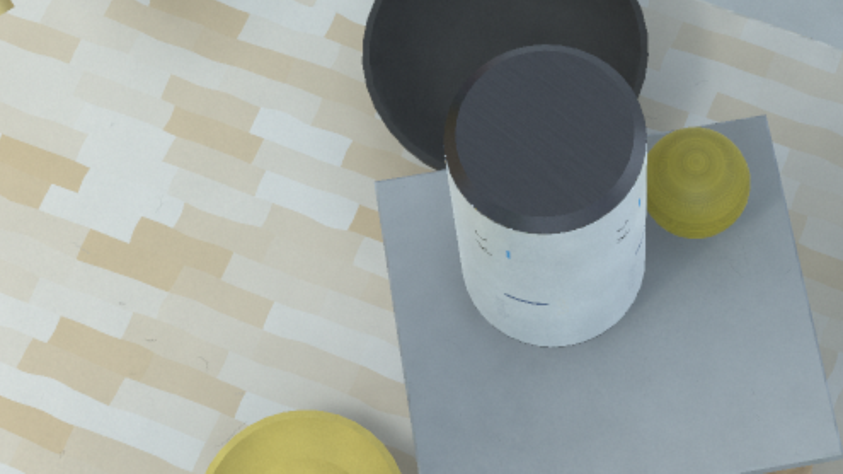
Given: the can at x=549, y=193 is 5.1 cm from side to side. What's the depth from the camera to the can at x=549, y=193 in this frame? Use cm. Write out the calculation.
Physical size ≈ 5.1 cm, as given
Edge pixels: (452, 196), (644, 196)
Size in the image = 644 − 452 = 192 px
Focal length ≈ 2770 px
Depth = focal length × physical size / size in the image = 2770 × 5.1 / 192 = 73.6 cm
